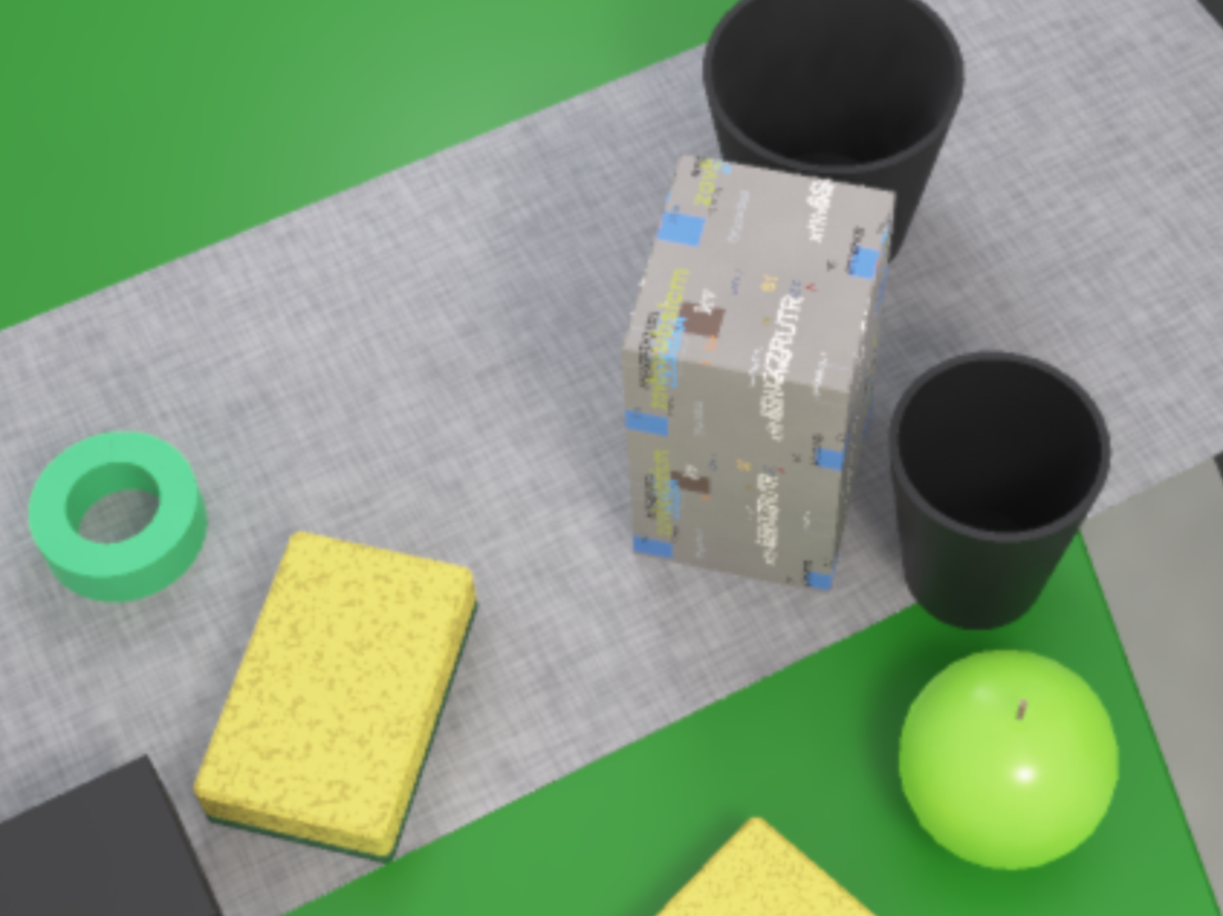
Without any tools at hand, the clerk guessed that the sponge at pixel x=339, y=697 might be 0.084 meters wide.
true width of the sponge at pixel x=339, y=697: 0.067 meters
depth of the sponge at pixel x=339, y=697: 0.713 meters
